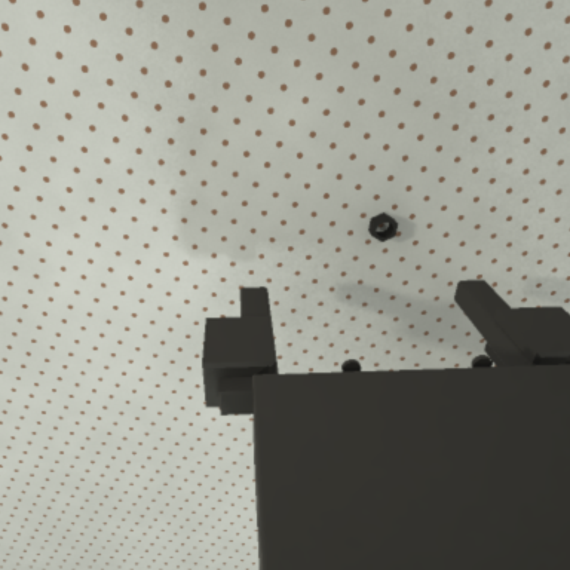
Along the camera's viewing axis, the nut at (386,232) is 176 mm out.
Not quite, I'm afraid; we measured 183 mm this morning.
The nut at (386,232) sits 183 mm from the camera.
